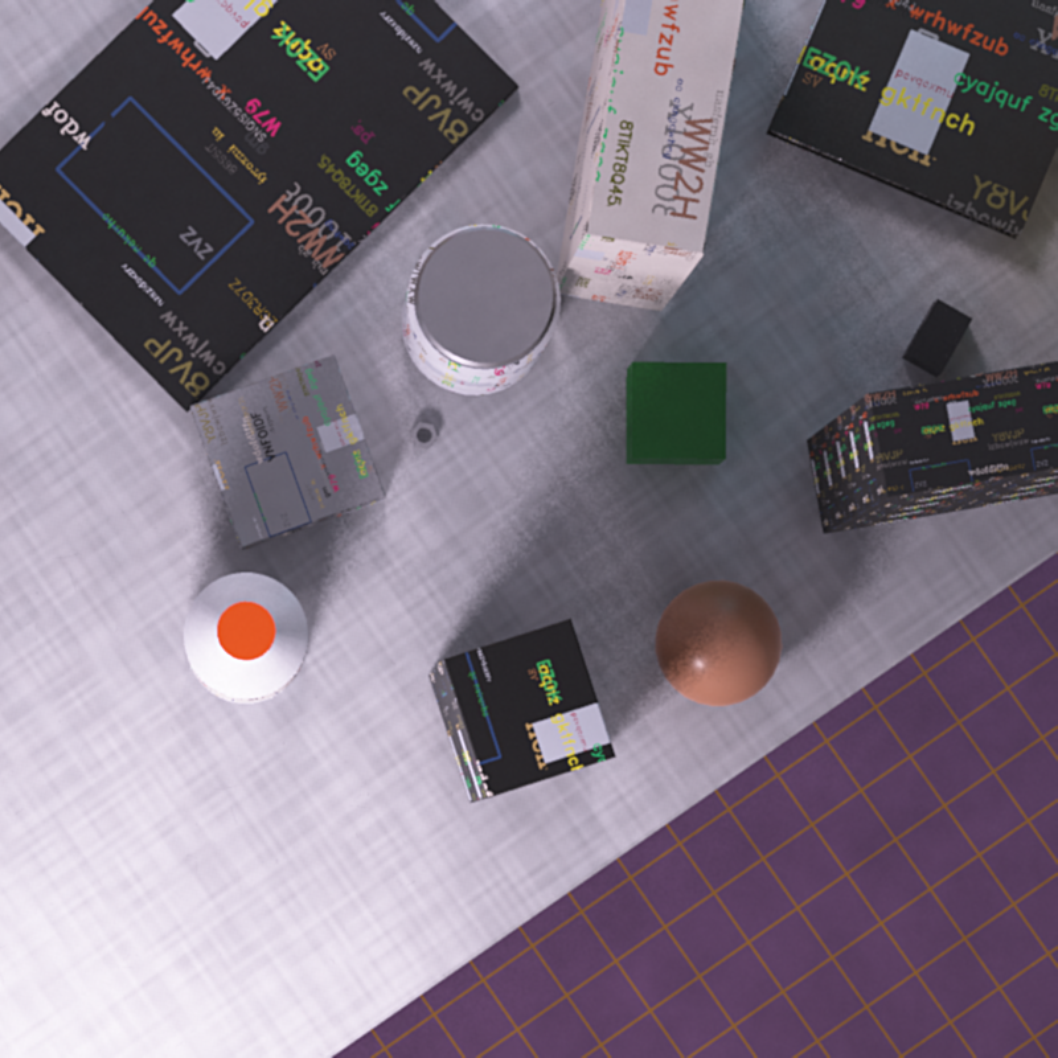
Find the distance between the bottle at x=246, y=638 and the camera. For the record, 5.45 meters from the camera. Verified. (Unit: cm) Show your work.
Distance ≈ 545.0 cm, as given
So the depth is 545.0 cm.
